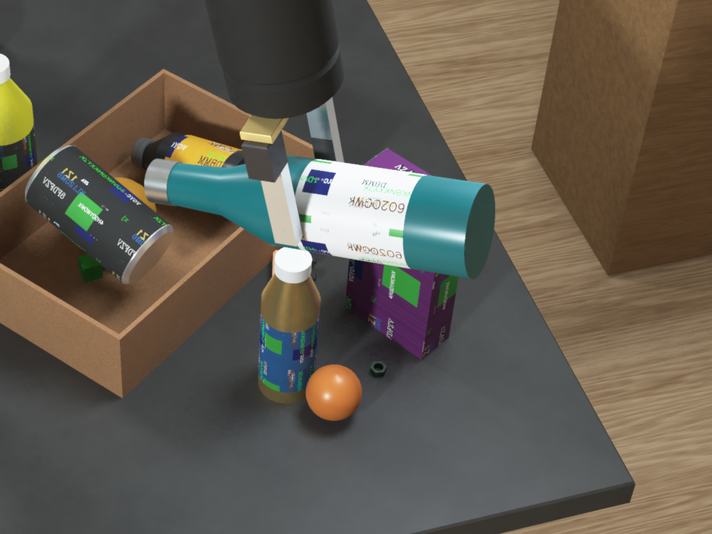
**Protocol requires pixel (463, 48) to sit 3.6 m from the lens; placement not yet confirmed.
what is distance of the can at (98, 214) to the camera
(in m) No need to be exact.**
1.4 m

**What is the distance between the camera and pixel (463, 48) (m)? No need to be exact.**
2.8 m

